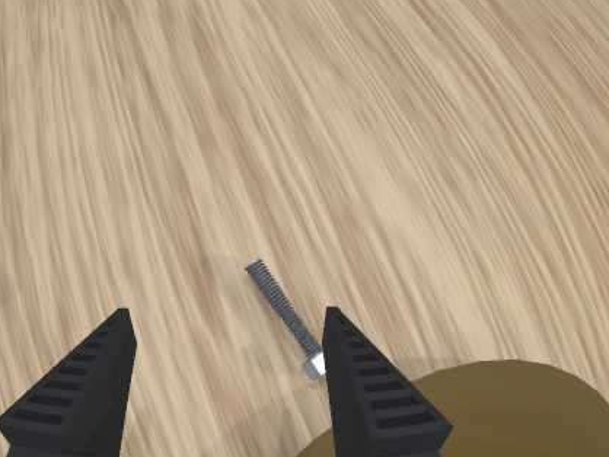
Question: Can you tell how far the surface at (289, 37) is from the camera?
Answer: Approx. 0.27 m.

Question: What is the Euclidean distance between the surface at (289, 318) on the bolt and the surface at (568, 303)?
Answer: Approx. 0.18 m.

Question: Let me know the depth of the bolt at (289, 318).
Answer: Approx. 0.2 m.

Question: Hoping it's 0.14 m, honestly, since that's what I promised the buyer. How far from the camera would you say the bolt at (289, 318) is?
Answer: Approx. 0.2 m.

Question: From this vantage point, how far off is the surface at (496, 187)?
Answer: Approx. 0.25 m.

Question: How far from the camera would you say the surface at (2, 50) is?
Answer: Approx. 0.24 m.

